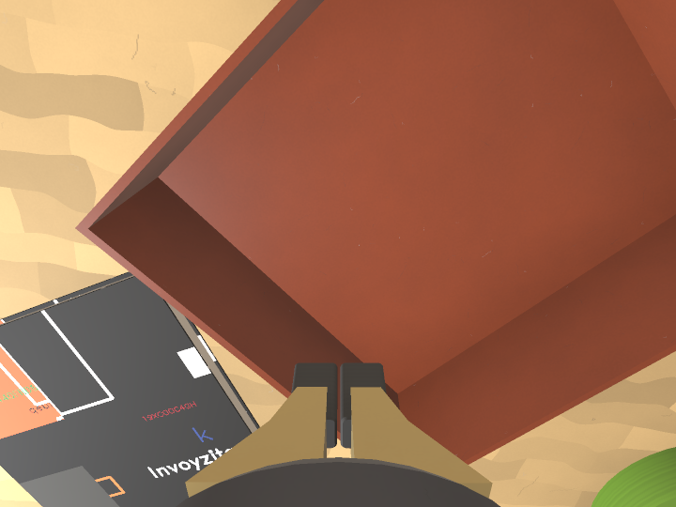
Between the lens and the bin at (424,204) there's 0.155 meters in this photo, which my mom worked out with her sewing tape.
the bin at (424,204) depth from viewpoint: 0.155 meters.
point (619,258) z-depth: 0.159 meters.
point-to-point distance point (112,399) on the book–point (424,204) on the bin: 0.153 meters.
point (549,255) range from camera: 0.163 meters.
